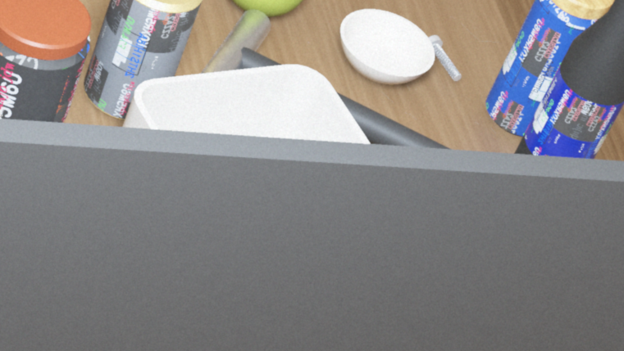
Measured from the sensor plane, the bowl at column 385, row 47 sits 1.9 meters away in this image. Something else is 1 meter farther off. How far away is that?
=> That would be 2.9 meters.
